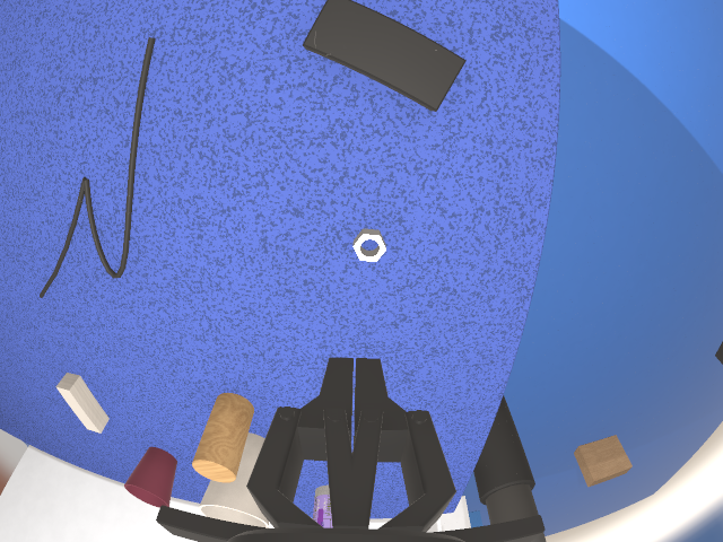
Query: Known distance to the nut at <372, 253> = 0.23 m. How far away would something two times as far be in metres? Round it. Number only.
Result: 0.46
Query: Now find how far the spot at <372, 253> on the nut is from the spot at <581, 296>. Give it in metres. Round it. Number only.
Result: 1.36
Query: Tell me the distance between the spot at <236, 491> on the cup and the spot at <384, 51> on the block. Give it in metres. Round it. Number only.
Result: 0.38
